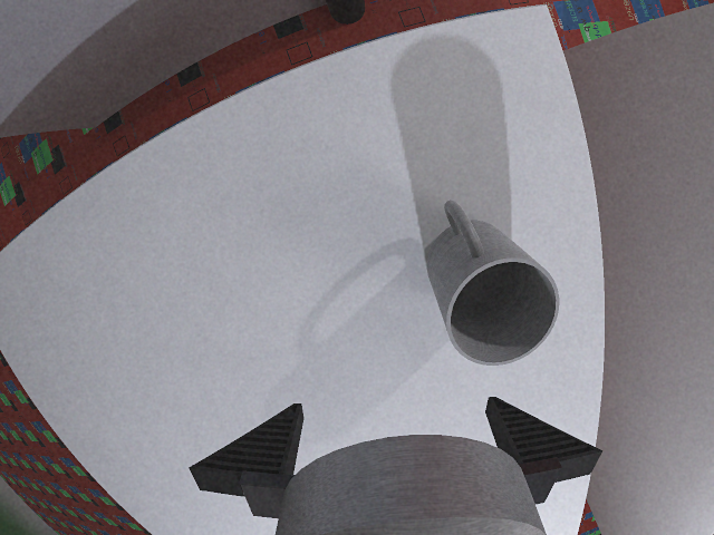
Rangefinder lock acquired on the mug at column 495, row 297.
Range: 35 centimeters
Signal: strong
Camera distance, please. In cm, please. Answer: 35 centimeters
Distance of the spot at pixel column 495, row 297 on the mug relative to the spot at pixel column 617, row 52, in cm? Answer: ~65 centimeters
